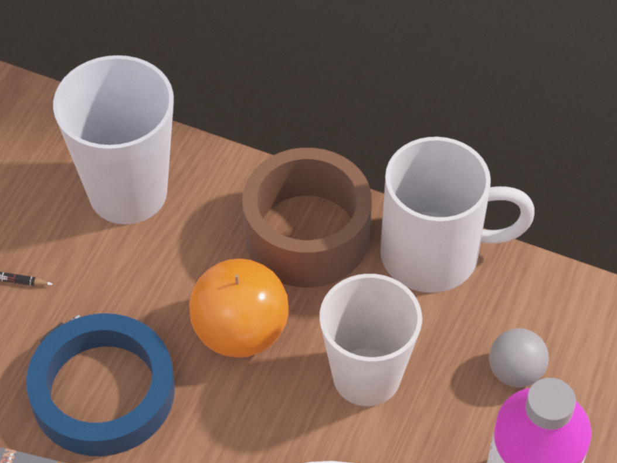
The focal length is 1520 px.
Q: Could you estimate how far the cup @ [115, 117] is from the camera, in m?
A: 1.189 m.
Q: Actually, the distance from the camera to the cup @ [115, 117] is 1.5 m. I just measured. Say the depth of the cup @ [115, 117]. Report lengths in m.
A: 1.5 m.
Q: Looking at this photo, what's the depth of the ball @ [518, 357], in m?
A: 1.366 m.
